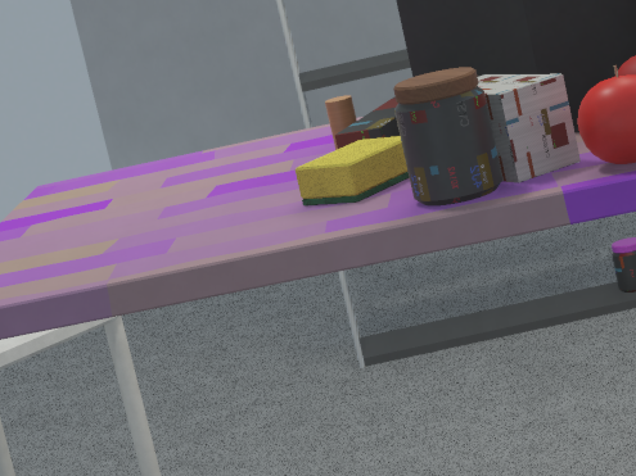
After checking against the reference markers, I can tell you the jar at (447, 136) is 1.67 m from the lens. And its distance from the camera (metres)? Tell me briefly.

You said it's 1.67 m.

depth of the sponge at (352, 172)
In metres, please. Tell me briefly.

That's 1.78 m.

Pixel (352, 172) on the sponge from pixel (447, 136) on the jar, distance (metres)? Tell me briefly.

Straight line: 0.14 m.

